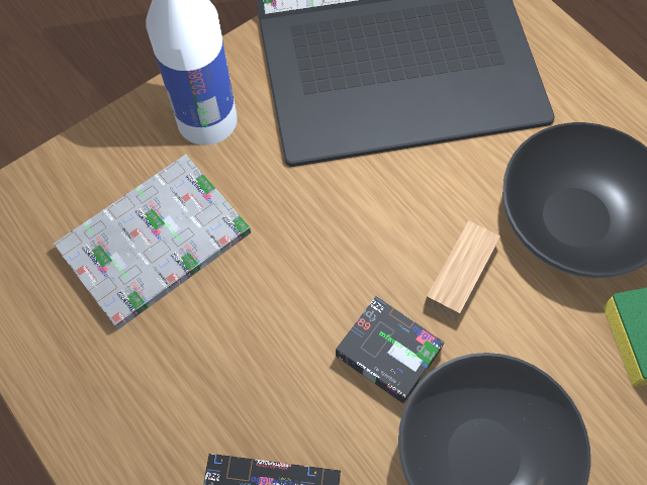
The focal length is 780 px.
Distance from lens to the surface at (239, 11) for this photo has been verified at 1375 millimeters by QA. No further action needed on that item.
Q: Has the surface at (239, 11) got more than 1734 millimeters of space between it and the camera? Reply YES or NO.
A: NO
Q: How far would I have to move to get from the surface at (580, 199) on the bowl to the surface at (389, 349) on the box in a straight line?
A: About 219 millimeters
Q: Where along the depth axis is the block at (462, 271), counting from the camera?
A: About 620 millimeters
